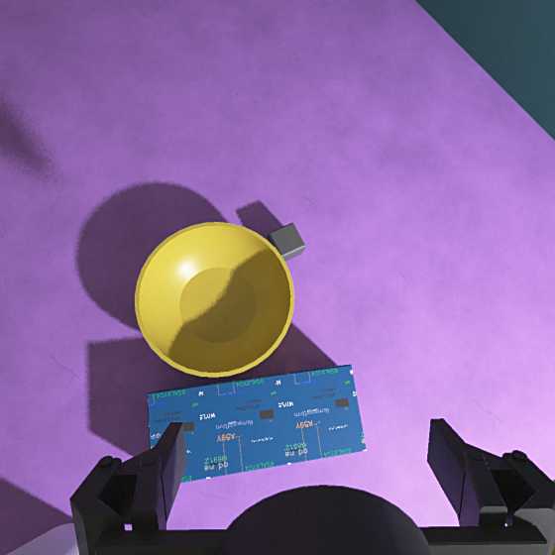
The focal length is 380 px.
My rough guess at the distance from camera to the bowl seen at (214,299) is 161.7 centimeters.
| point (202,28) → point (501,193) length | 34.6 centimeters |
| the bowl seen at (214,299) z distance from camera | 31.4 centimeters |
